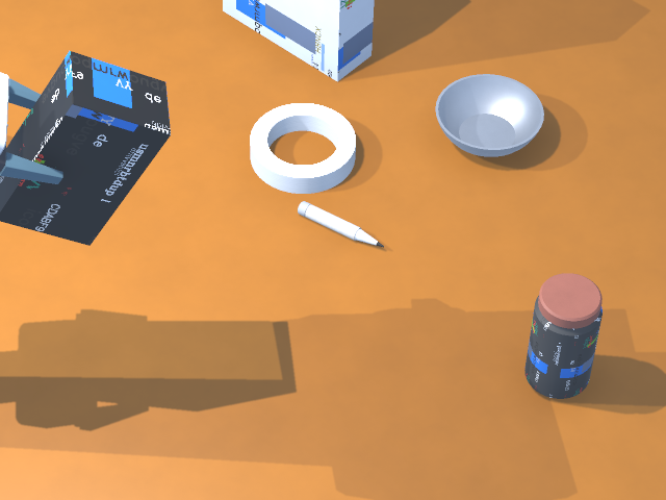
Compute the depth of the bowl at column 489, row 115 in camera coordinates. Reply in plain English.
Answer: I'd estimate 205 cm.
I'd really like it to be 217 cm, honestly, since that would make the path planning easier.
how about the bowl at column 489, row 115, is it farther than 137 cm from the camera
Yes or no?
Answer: Yes.
